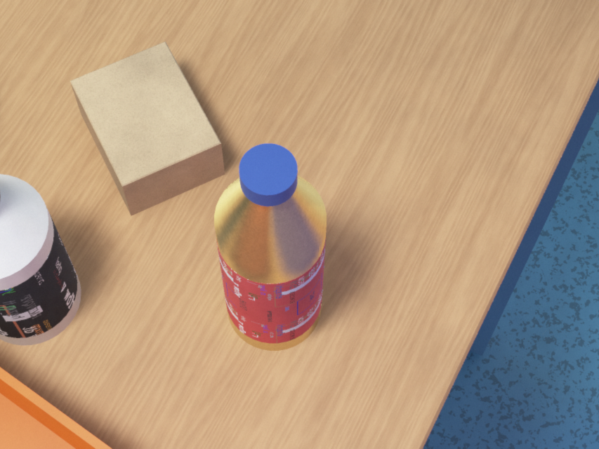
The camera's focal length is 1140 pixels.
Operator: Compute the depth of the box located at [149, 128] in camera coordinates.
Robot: The camera is 30 inches from the box located at [149, 128].
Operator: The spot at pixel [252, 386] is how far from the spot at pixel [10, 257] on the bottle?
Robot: Approximately 7.2 inches.
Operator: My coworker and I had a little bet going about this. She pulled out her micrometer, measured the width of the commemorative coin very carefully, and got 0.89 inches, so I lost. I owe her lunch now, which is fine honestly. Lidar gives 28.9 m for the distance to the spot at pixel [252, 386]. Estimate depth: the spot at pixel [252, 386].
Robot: I think there's been a mix-up: it looks like 28.9 inches, not 28.9 m.
